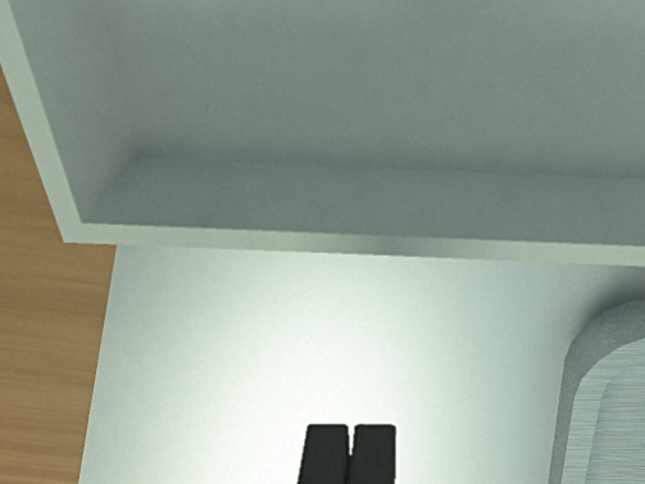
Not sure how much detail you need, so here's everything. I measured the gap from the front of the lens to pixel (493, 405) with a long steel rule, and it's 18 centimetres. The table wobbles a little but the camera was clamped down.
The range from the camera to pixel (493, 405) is 18 centimetres.
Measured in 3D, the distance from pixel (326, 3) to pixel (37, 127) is 6 centimetres.
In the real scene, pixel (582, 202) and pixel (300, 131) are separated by 6 centimetres, point to point.
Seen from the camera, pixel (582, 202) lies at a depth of 12 centimetres.
